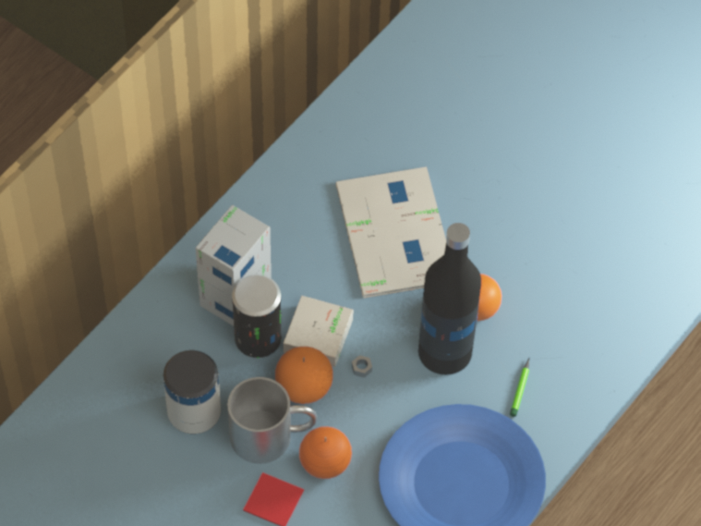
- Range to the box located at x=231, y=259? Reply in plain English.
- Measured from the camera, the box located at x=231, y=259 is 2.98 m away.
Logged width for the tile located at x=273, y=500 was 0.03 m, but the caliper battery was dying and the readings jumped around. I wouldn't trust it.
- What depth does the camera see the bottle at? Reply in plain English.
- Relative to the camera, the bottle sits at a depth of 2.9 m.
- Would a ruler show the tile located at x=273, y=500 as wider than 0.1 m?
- No.
